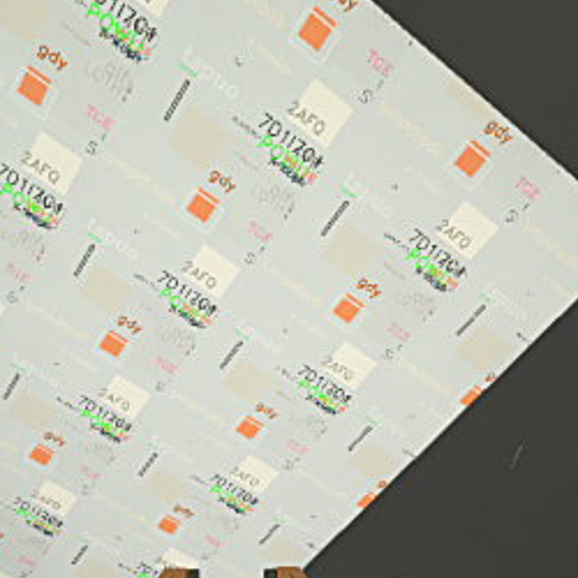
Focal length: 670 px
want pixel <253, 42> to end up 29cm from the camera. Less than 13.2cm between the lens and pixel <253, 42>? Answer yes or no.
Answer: no
